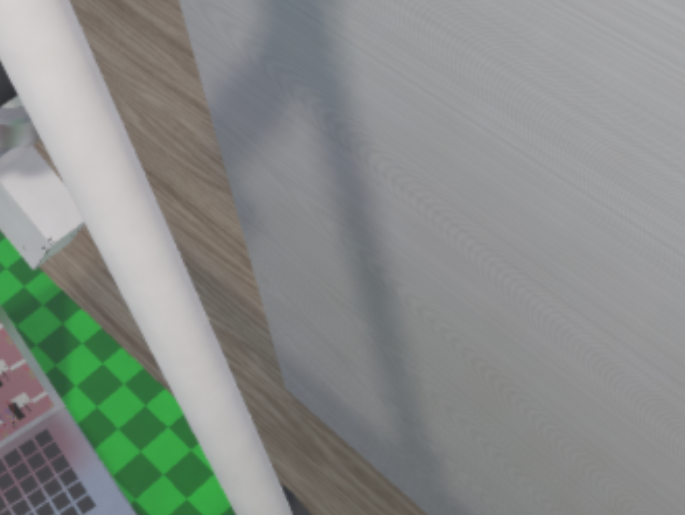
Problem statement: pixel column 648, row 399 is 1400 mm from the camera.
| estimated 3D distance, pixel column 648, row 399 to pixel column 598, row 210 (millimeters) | 306 |
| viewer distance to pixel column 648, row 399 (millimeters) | 1400 |
